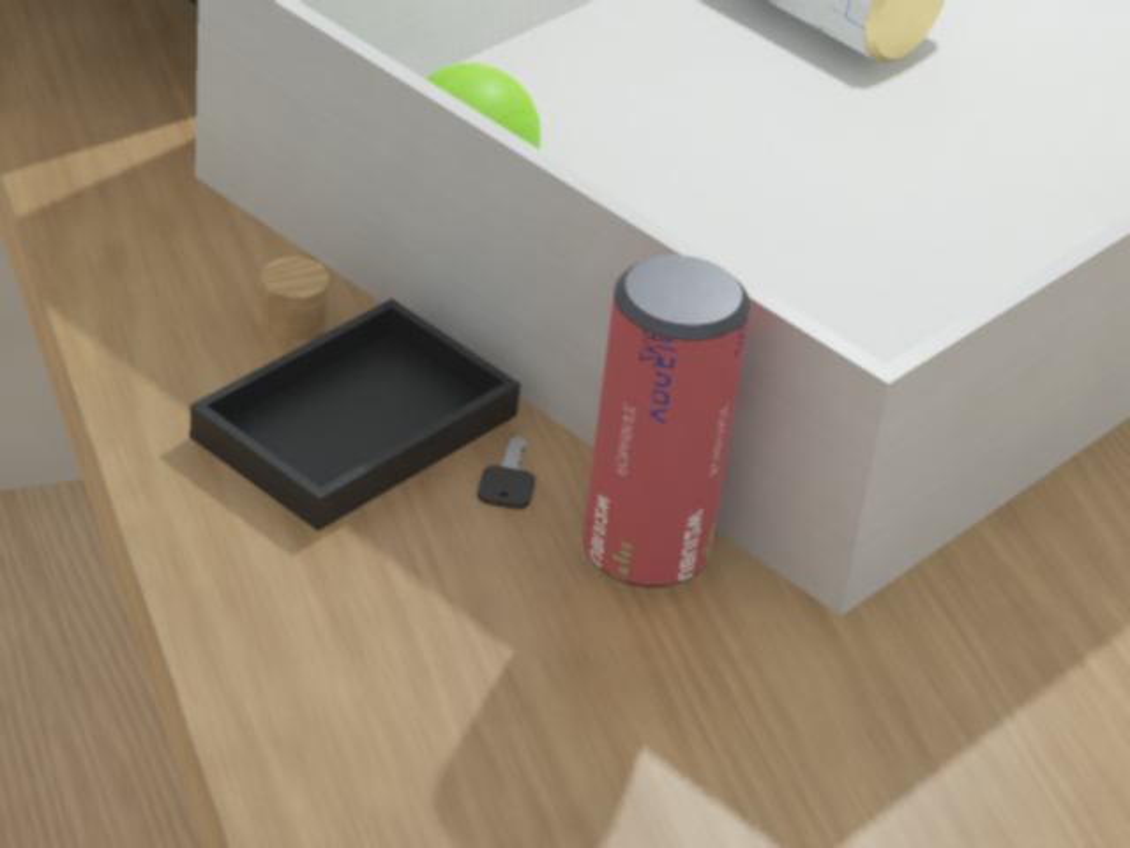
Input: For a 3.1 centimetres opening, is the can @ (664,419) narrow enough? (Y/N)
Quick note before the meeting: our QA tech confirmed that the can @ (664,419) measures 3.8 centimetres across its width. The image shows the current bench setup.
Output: N.
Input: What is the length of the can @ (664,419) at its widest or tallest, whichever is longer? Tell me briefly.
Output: Along its longest axis, the can @ (664,419) measures 10.1 centimetres.
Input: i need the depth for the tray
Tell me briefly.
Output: Relative to the camera, the tray sits at a depth of 93.5 centimetres.
